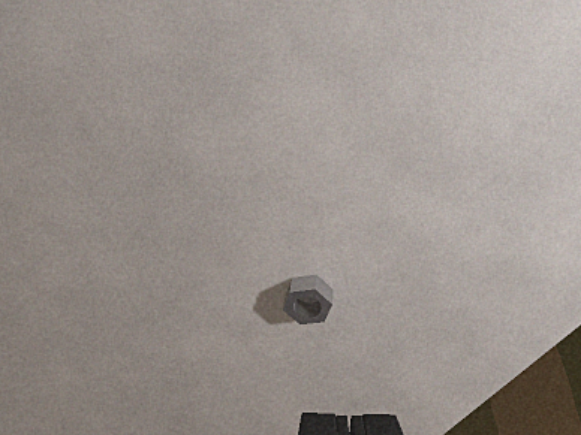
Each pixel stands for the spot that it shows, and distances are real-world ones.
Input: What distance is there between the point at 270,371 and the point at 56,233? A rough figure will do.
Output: 20 cm
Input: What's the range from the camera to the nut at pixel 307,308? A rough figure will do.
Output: 48 cm
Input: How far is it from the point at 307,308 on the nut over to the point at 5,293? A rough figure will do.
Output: 24 cm
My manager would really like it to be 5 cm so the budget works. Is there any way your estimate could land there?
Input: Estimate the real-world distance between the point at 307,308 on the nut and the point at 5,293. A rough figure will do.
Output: 24 cm
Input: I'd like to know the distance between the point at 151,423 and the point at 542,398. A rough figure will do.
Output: 38 cm
